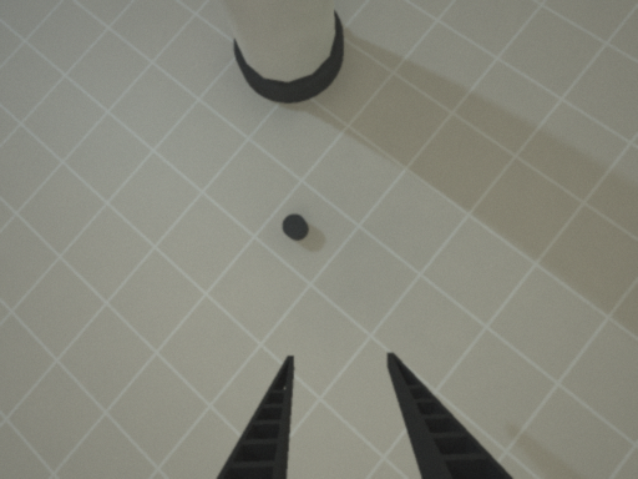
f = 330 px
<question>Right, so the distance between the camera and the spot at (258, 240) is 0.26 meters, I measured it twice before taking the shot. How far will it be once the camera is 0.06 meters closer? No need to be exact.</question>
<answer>0.2 meters</answer>
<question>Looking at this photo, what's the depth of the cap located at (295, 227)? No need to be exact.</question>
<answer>0.24 meters</answer>
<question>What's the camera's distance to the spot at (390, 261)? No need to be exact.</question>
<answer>0.25 meters</answer>
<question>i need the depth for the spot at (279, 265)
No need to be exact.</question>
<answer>0.26 meters</answer>
